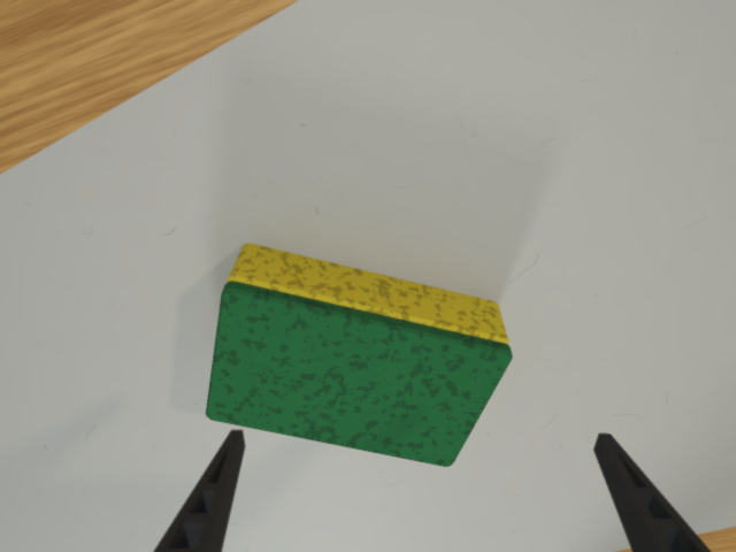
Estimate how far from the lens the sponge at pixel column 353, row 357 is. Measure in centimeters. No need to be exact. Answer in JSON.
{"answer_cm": 19}
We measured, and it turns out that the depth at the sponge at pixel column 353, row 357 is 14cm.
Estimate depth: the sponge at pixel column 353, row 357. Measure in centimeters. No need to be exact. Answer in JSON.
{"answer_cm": 14}
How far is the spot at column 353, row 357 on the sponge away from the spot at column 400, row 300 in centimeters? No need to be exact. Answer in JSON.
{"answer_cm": 2}
